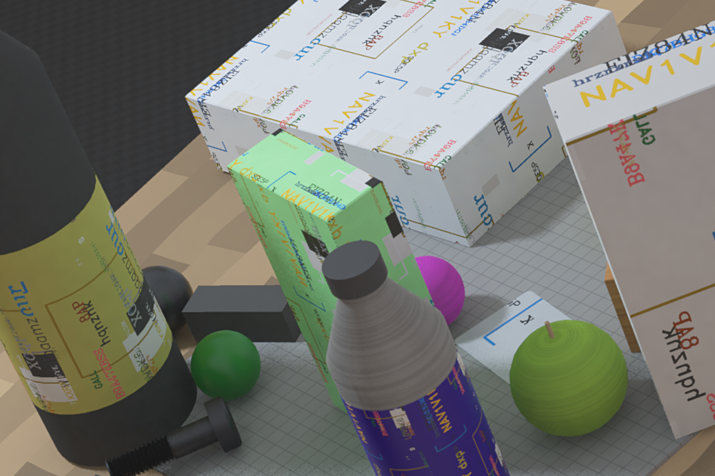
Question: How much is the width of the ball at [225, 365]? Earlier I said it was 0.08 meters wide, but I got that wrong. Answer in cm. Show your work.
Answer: Depth ≈ 175.8 cm
Edge pixels: (194, 381), (256, 350)
Apparent size = √((256 - 194)² + (381 - 350)²) = 69 px
Focal length ≈ 3130 px
Real size = depth · apparent size / focal length = 175.8 · 69 / 3130 = 3.9 cm
